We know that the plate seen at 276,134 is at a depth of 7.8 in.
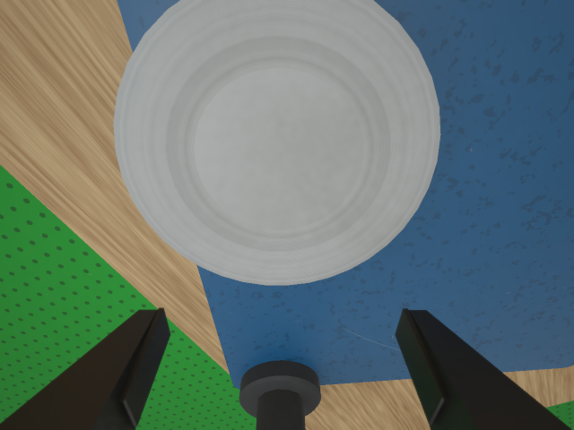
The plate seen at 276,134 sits 7.8 in from the camera.
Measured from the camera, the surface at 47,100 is 7.4 in away.
